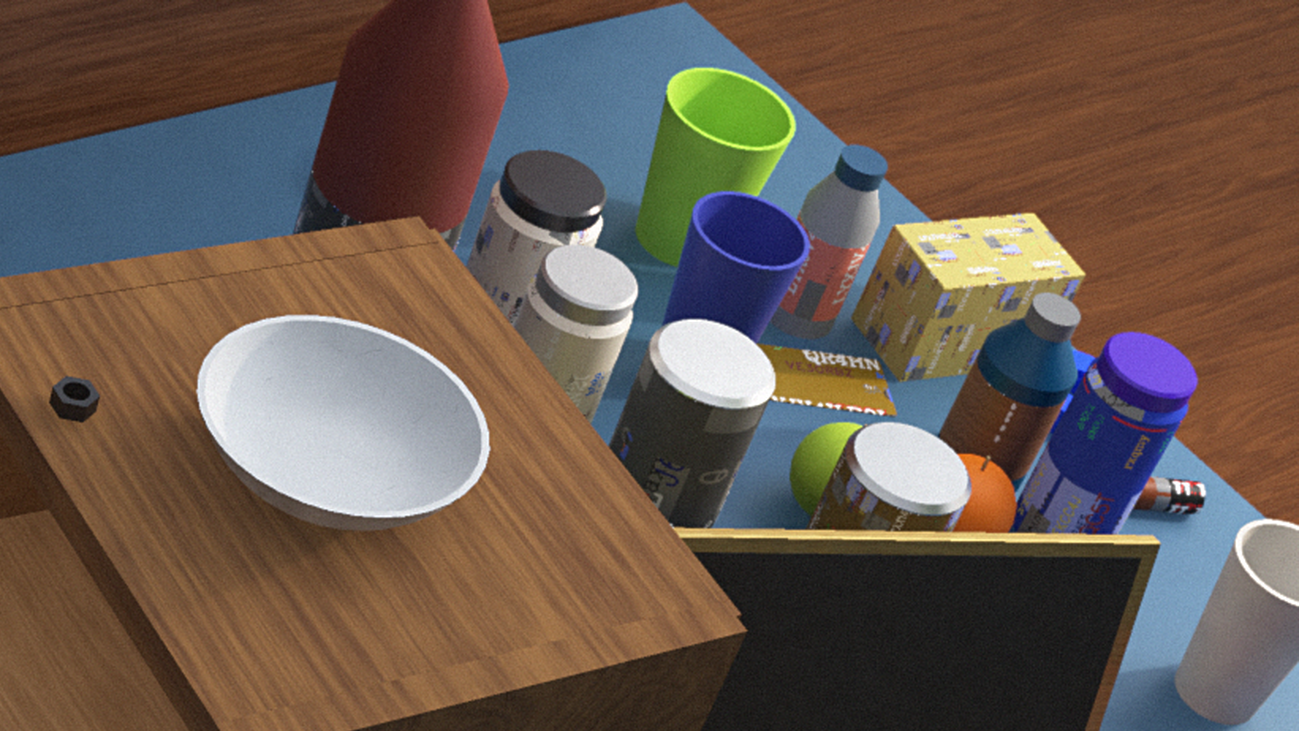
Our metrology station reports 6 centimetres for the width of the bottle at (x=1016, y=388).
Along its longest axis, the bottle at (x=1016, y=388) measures 11 centimetres.
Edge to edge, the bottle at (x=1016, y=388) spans 6 centimetres.
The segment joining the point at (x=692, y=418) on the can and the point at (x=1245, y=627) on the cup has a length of 35 centimetres.
